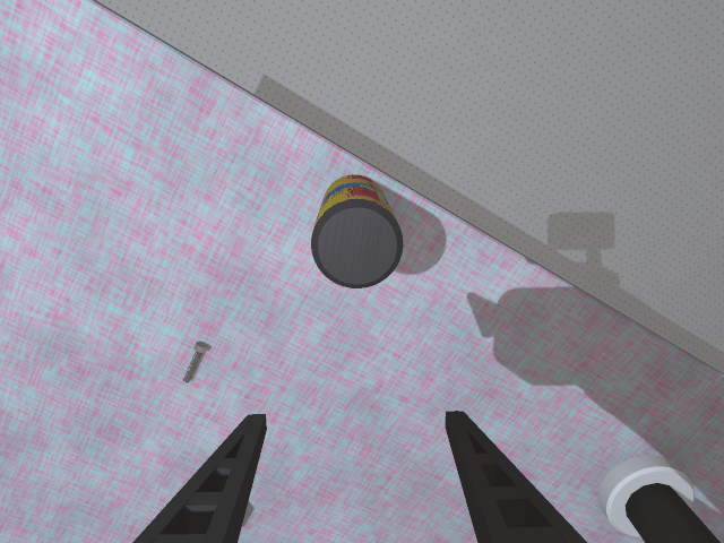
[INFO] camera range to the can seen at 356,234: 262 mm.
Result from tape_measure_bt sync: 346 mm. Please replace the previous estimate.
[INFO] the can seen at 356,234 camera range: 346 mm.
